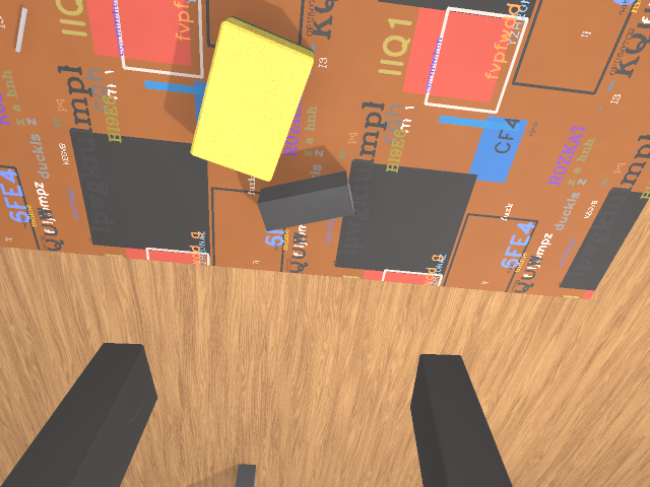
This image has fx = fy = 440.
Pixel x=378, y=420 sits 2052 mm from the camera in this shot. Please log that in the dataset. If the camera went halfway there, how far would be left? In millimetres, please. 1026 mm
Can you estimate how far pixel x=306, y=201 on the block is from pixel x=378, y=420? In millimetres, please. 1825 mm
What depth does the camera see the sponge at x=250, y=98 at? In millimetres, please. 410 mm
